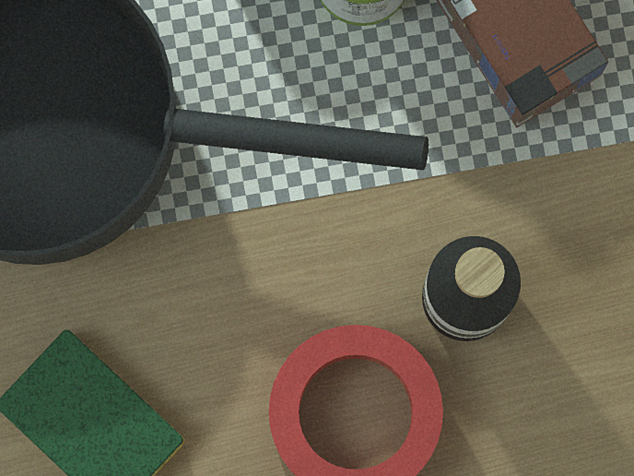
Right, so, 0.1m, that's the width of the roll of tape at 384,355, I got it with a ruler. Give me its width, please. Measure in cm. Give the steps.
Physical span = 10.0 cm (from the question)
No estimate is needed, so the answer is 10.0 cm.
